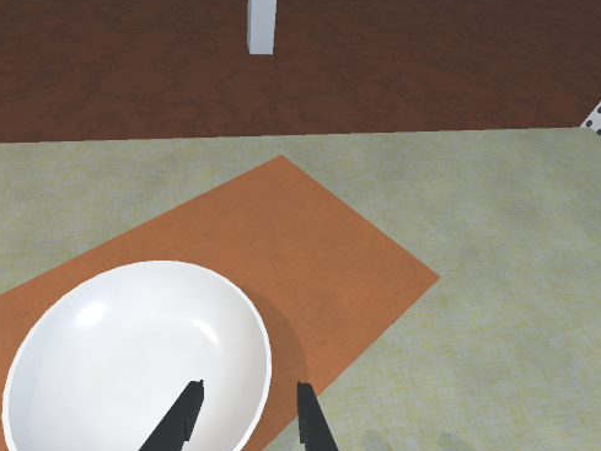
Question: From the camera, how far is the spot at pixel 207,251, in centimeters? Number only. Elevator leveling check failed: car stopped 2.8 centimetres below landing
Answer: 31.4

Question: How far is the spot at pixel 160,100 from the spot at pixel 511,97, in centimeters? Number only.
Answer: 165.1

